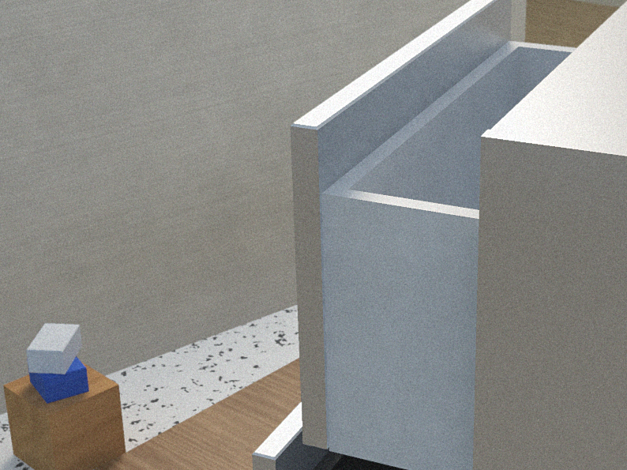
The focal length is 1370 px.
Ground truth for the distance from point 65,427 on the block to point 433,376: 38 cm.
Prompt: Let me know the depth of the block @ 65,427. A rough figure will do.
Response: 88 cm

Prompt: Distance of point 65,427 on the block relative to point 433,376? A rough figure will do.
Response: 38 cm

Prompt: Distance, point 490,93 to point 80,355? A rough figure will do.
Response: 62 cm

